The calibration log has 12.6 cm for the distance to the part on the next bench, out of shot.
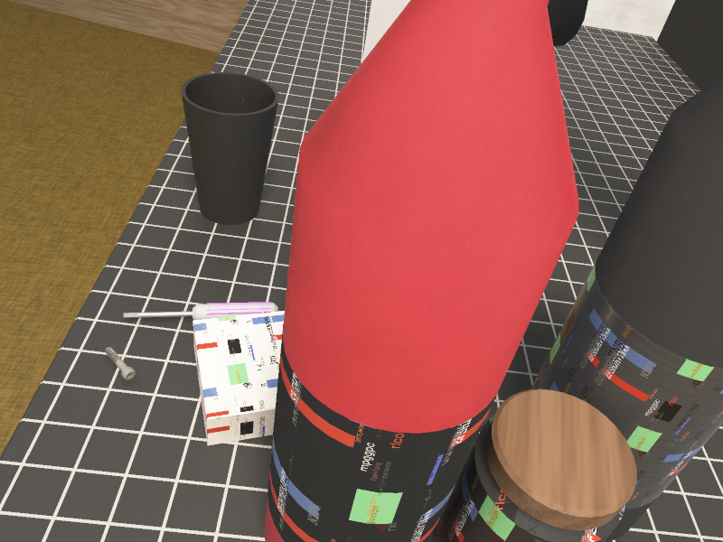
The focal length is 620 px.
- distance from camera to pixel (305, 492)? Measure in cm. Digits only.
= 25.4
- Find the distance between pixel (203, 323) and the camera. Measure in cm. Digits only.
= 40.6
